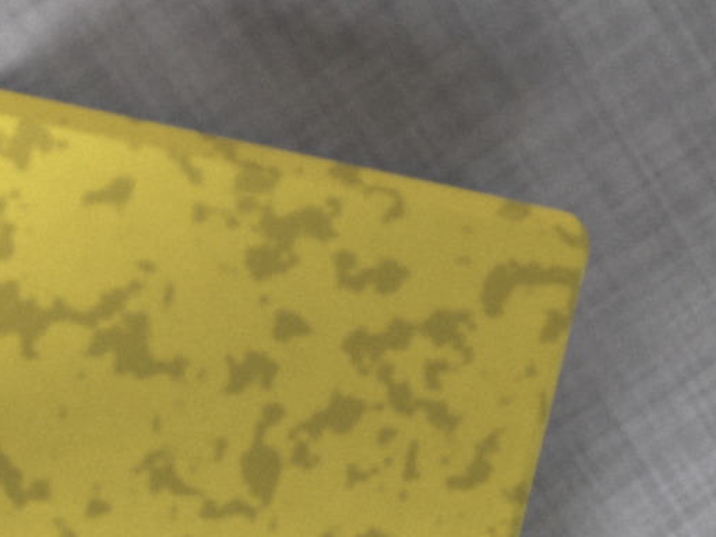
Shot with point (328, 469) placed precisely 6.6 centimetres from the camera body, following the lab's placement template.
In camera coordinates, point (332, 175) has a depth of 6.3 centimetres.
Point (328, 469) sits 6.6 centimetres from the camera.
